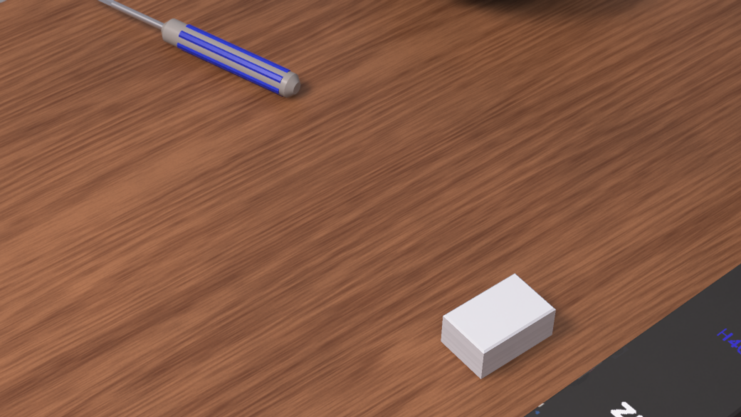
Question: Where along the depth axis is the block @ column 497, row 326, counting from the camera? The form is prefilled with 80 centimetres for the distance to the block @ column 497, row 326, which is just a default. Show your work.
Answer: Actual size: about 2.5 cm
Edges: (479, 295), (517, 356)
Size in the image = sqrt((517 - 479)^2 + (356 - 295)^2) = 72 px
Focal length: about 1760 px
Depth = focal length * actual size / size in the image = 1760 * 2.5 / 72 = 61.1 cm
